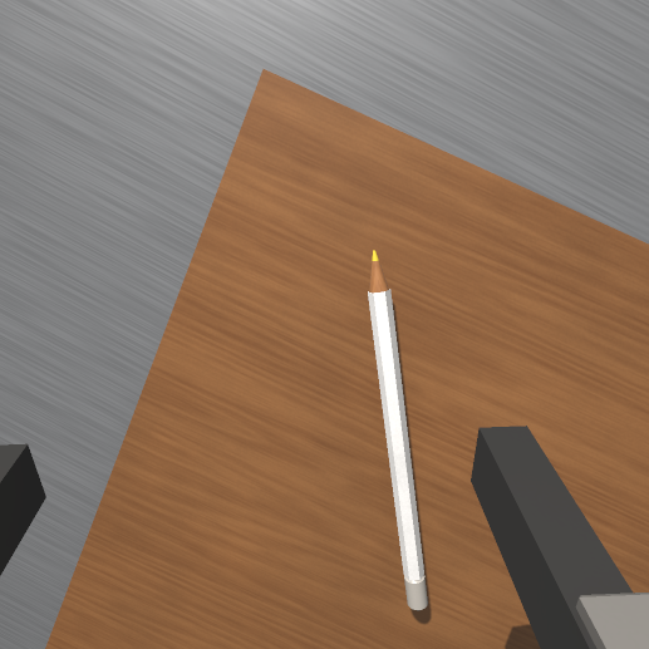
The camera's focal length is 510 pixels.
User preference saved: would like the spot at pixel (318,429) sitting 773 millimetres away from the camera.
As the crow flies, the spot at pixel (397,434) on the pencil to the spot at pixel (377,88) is 115 millimetres.
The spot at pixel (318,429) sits 188 millimetres from the camera.
